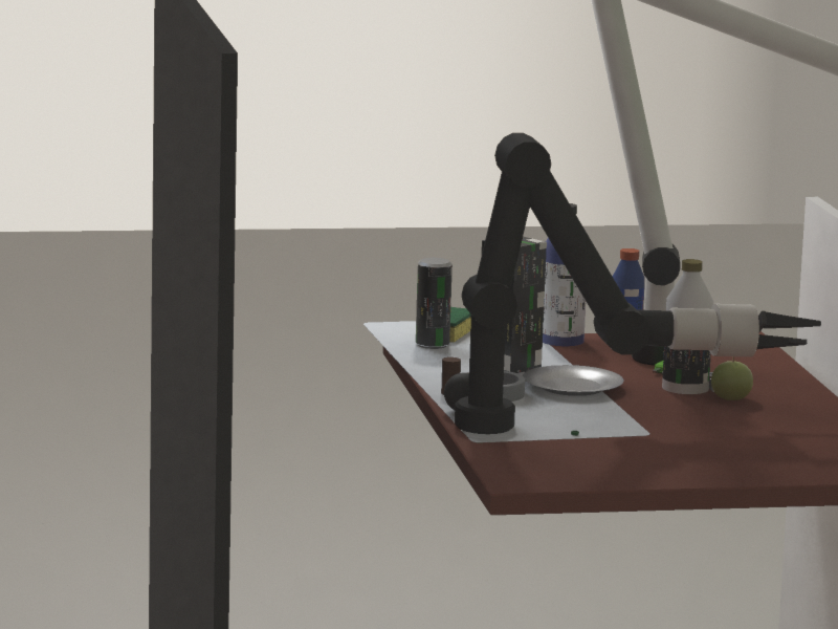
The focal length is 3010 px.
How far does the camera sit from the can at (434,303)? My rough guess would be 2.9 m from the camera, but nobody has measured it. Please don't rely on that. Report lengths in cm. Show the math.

Real size ≈ 5.1 cm
Endpoints: (417, 302), (451, 303)
Size in pixels = √((451 - 417)² + (303 - 302)²) = 34 px
Distance from the camera = focal length × real size / size in pixels = 3010 × 5.1 / 34 = 451.5 cm
